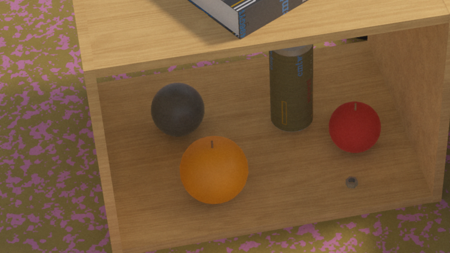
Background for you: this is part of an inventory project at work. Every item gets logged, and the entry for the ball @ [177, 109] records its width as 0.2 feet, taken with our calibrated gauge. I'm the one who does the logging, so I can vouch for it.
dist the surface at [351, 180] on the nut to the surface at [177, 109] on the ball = 0.7 feet.
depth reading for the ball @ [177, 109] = 4.7 feet.
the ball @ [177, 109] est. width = 0.2 feet.
